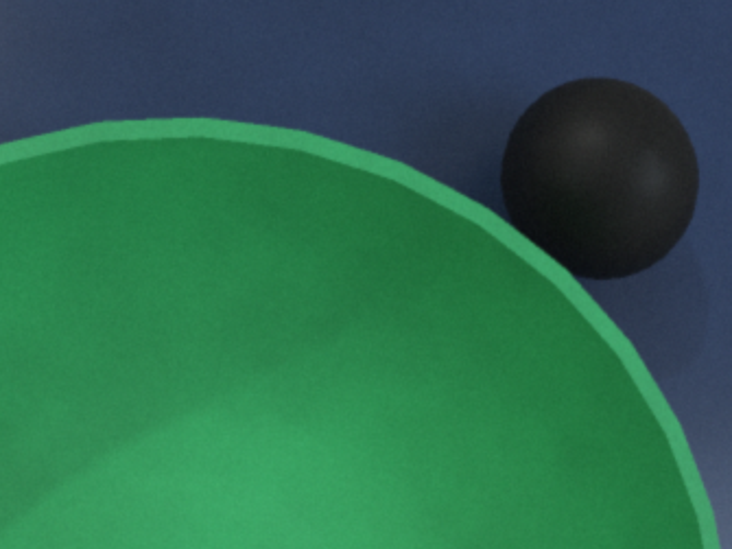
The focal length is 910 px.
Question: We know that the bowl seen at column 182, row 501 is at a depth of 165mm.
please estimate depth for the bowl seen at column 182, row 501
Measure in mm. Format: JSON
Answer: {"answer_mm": 165}

